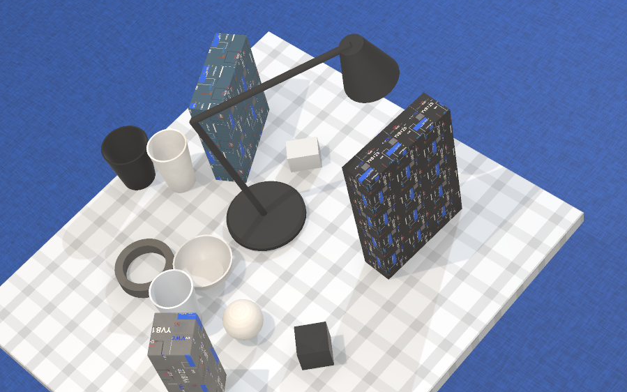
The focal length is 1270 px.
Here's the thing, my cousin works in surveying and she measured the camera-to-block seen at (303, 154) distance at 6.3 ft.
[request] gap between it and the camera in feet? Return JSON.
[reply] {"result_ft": 6.3}
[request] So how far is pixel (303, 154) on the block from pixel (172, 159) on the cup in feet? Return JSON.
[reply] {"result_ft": 0.6}
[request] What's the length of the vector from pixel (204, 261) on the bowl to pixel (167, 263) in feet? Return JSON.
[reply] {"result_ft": 0.2}
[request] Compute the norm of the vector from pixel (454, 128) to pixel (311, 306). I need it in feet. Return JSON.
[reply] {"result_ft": 3}
